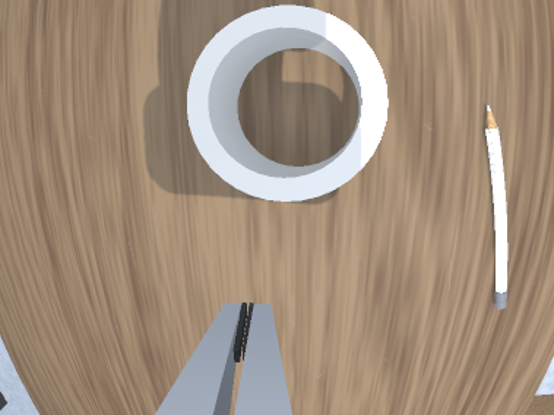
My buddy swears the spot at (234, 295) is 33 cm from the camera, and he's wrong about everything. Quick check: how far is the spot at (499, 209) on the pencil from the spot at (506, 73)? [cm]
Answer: Estimated: 8.8 cm.
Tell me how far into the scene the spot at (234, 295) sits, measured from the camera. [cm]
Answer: Approximately 24.7 cm.
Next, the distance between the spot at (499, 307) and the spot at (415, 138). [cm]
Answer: 13.2 cm
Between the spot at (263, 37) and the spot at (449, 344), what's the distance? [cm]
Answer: I get 24.2 cm.
